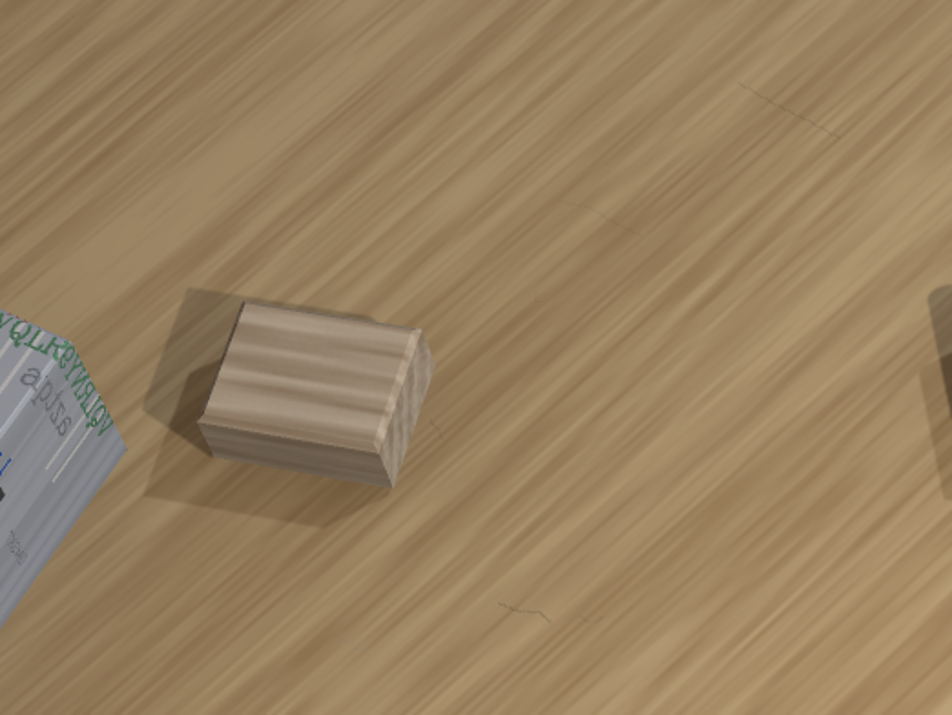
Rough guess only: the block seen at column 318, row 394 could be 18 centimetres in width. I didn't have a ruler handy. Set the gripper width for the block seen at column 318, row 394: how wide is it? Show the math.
Distance ≈ 68.5 cm
Edge pixels: (216, 375), (418, 410)
Size in the image = √((418 - 216)² + (410 - 375)²) = 205 px
Focal length ≈ 3530 px
Real size = distance × size in the image / focal length = 68.5 × 205 / 3530 = 4.0 cm
